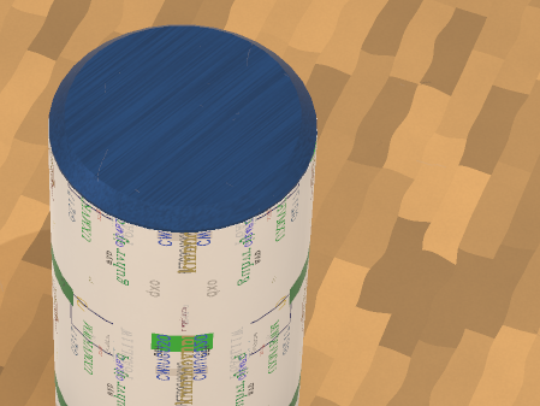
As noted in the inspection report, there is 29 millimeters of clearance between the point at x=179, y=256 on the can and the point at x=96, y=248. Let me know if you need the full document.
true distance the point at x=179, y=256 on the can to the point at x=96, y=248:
29 millimeters
